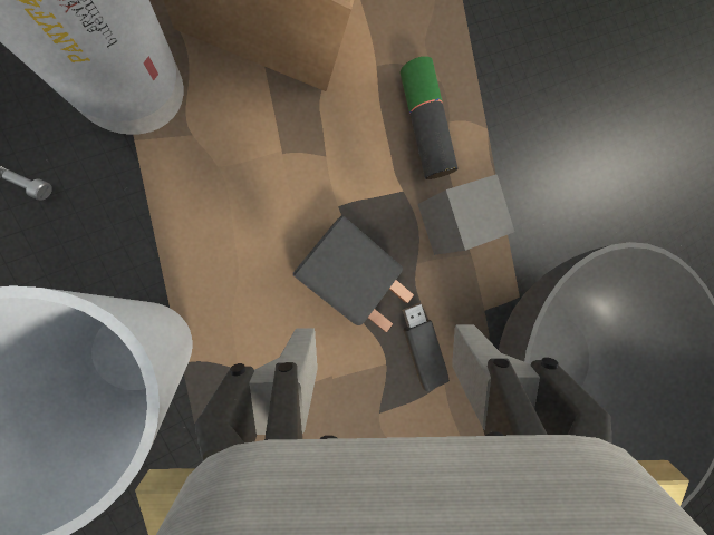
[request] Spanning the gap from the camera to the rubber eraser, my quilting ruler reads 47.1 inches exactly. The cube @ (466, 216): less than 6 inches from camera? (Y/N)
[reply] N
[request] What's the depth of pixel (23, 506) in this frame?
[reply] ~3.6 inches
